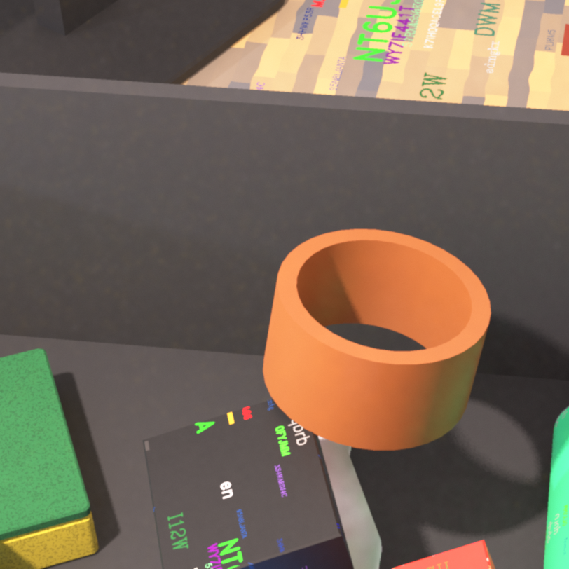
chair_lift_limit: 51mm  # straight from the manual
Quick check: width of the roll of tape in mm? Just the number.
89
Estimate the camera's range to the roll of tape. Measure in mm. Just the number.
675
